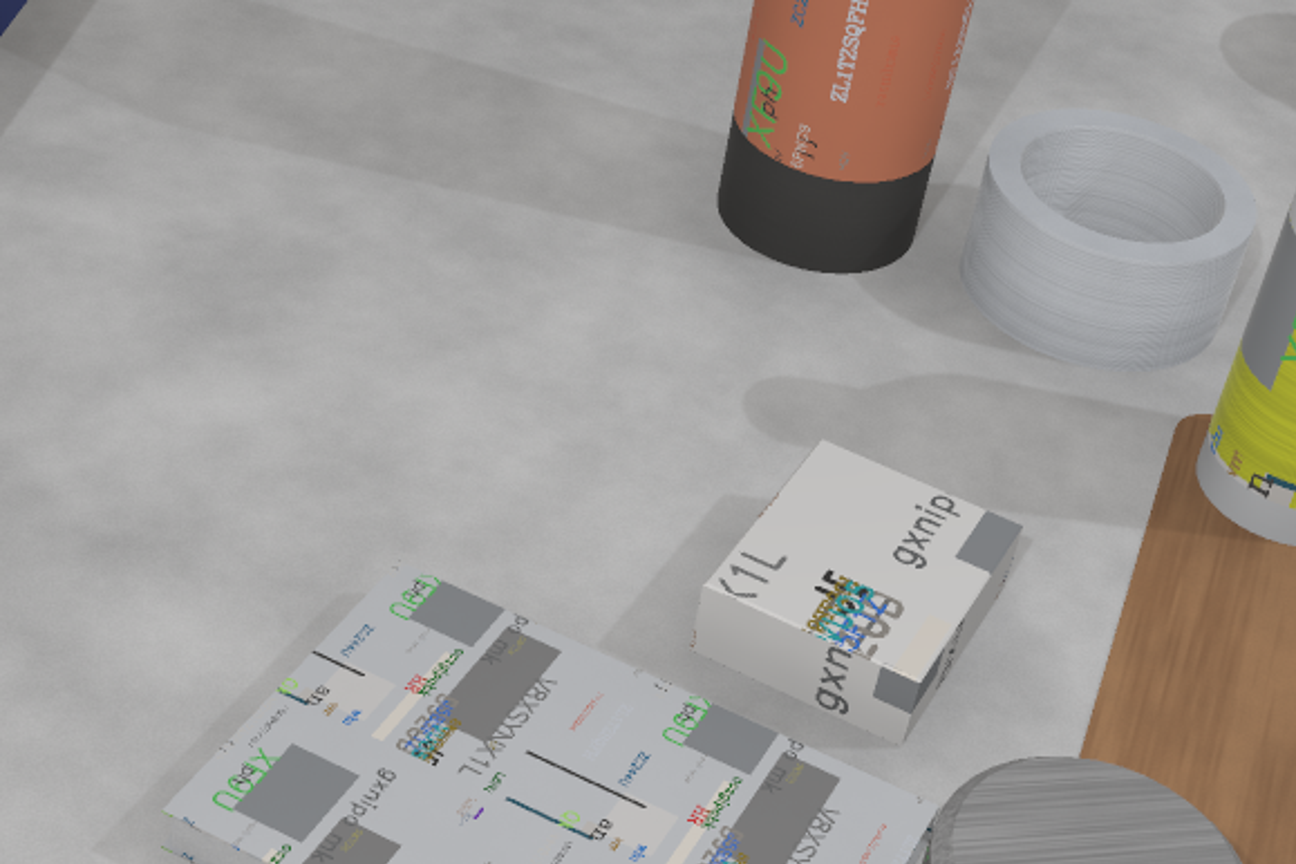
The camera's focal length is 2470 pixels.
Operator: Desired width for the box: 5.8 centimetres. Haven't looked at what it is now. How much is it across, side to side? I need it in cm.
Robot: 7.5 centimetres
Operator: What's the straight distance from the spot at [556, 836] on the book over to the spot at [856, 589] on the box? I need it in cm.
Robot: 12.9 centimetres
